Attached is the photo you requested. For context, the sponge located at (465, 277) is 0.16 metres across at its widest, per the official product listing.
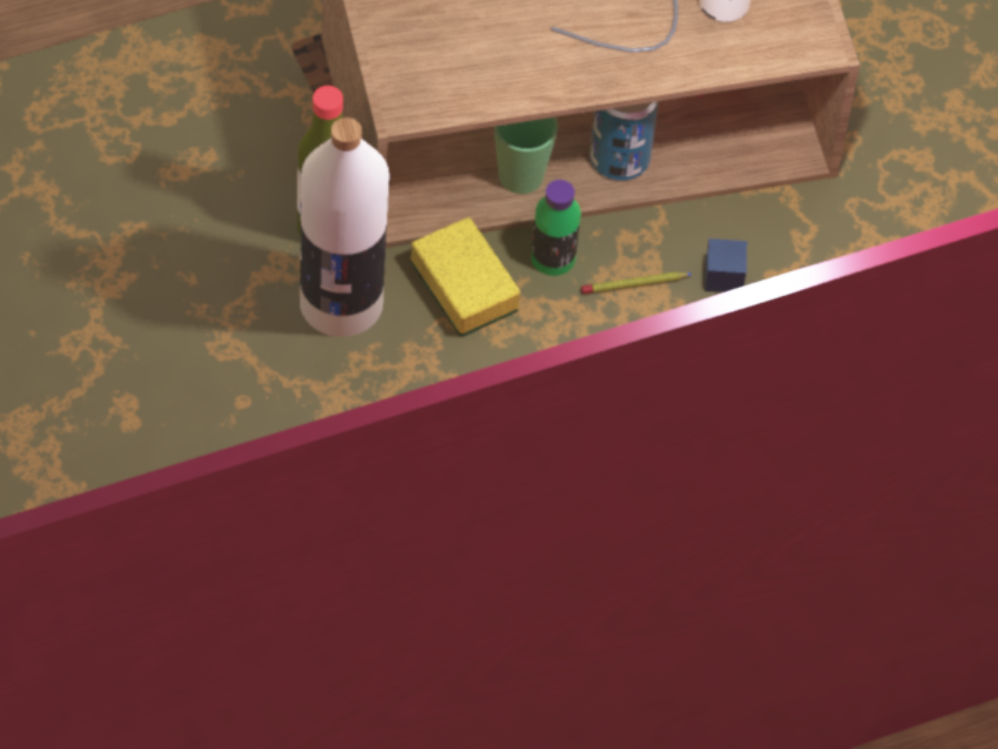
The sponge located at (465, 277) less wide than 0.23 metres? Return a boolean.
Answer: true
